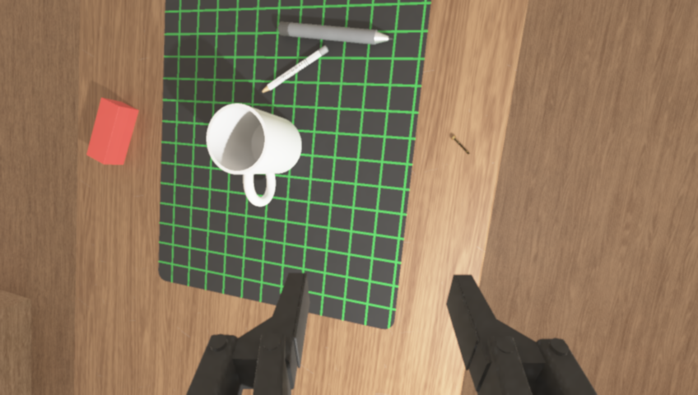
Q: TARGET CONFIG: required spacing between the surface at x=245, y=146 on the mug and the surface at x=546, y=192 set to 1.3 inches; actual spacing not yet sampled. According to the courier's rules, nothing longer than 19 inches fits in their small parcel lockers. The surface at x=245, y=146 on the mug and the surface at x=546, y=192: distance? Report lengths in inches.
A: Around 44.1 inches
